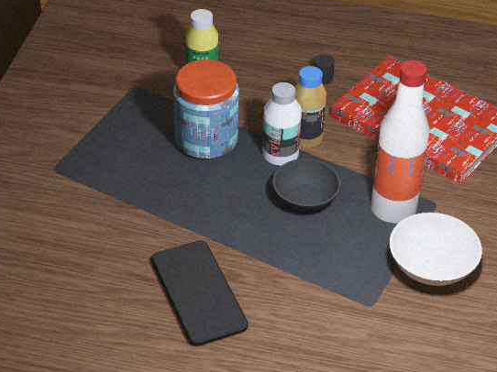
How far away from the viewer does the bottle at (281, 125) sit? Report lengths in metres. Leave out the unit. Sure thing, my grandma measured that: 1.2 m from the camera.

1.2

